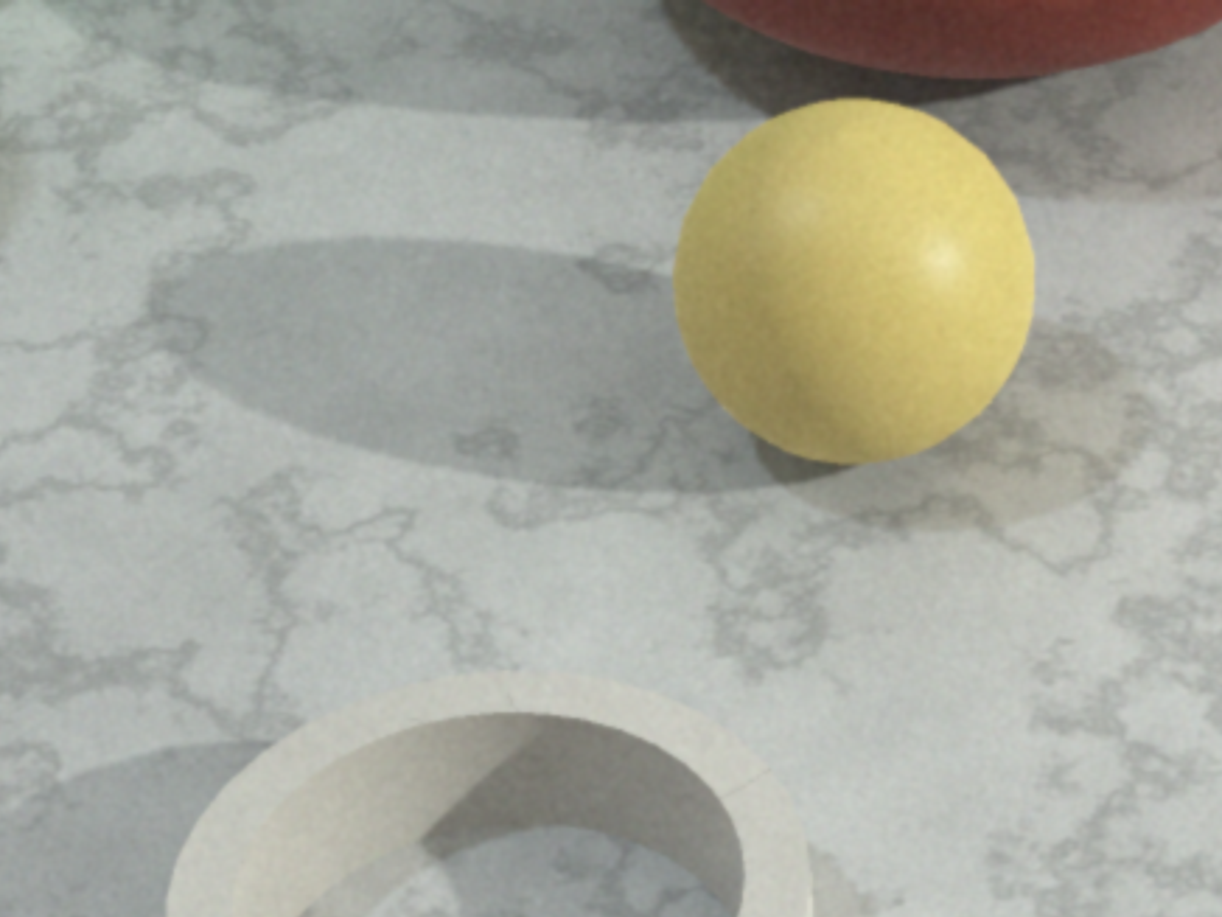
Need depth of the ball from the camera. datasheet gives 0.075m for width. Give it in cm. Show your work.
Physical size: about 7.5 cm (from the question)
Endpoints: (674, 280), (1032, 280)
Size in pixels = 1032 - 674 = 358 px
Focal length: about 3990 px
Distance = focal length * physical size / size in pixels = 3990 * 7.5 / 358 = 83.6 cm
